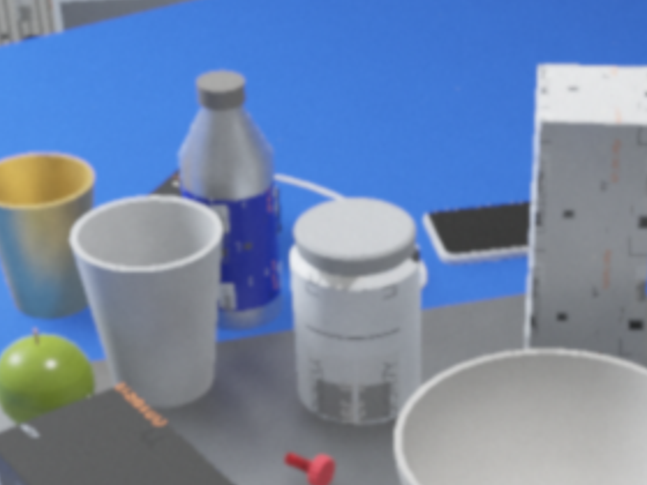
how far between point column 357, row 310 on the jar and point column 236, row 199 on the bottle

14.2 cm.

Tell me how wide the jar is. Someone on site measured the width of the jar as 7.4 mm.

About 7.4 cm, going by the photo. Is 7.4 mm a typo?

